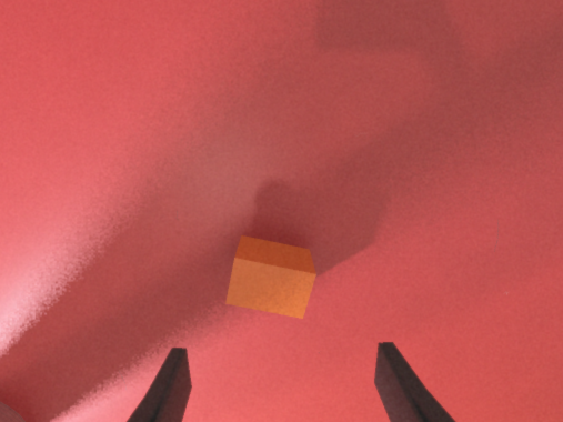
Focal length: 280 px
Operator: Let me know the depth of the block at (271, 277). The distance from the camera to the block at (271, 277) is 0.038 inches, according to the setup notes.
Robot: It looks closer to 6.5 inches, so I'd double-check that 0.038 inches.
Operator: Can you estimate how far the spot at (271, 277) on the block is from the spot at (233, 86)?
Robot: 4.6 inches
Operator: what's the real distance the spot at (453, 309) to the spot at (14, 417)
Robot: 15.4 inches
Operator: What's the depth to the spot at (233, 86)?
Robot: 6.5 inches
